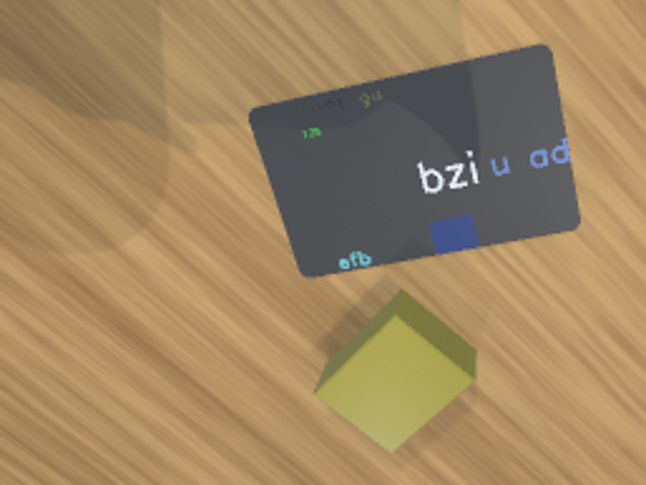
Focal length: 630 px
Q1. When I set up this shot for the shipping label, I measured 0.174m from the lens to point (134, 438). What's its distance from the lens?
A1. Depth: 0.174m.

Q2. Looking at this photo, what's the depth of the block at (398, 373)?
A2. That's 0.133m.

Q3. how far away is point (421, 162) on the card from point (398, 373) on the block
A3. Straight line: 0.044m.

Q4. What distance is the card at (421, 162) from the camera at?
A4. 0.125m from the camera.

